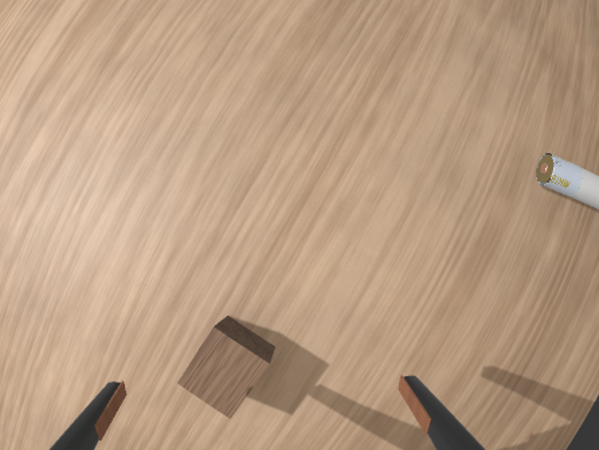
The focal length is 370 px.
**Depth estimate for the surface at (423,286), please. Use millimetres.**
200

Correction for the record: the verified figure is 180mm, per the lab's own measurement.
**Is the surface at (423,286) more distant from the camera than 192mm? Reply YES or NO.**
NO

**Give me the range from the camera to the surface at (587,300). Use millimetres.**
178

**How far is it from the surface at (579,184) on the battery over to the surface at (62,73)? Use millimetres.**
323

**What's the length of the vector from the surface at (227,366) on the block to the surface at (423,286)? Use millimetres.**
105

